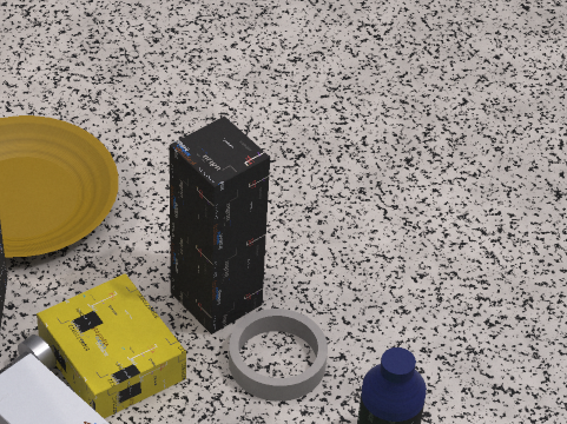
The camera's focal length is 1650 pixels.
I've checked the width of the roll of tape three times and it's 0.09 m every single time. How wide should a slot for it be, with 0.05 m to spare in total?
0.14 m

